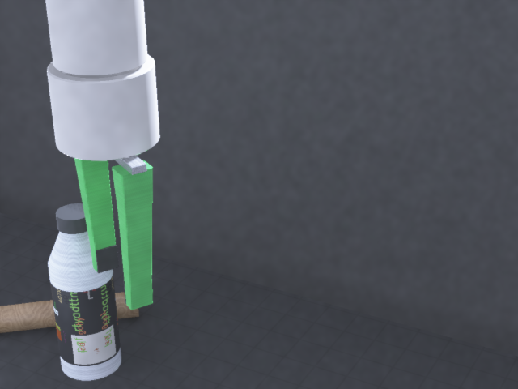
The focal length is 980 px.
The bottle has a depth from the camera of 811 millimetres.
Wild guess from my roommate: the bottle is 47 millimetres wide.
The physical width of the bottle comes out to 52 millimetres.
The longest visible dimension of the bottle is 157 millimetres.
